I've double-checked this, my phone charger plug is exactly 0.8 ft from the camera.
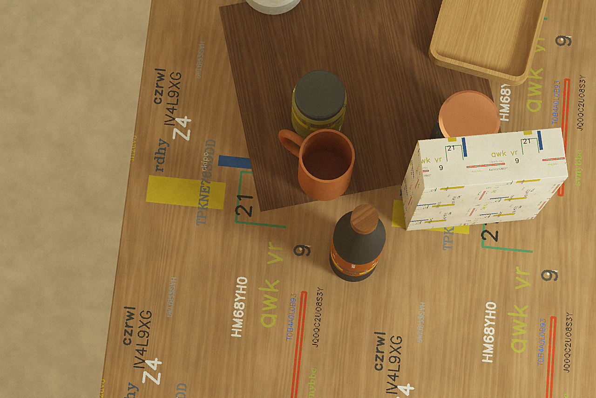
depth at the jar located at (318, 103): 5.6 ft
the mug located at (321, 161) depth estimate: 5.9 ft
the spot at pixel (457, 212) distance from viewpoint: 5.6 ft
